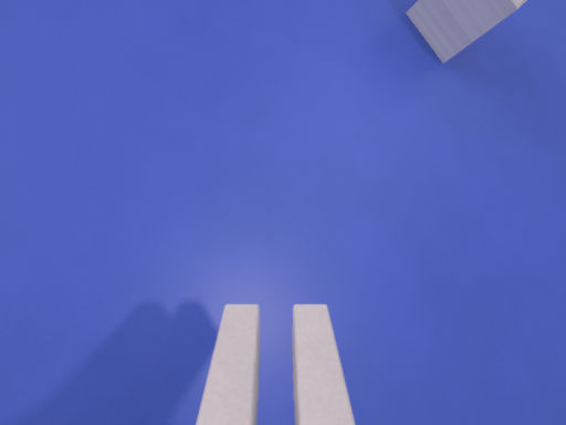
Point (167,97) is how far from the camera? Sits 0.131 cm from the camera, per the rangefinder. Roughly 0.131 m. The 0.131 cm figure must have the wrong number or unit.
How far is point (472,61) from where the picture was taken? 0.2 m
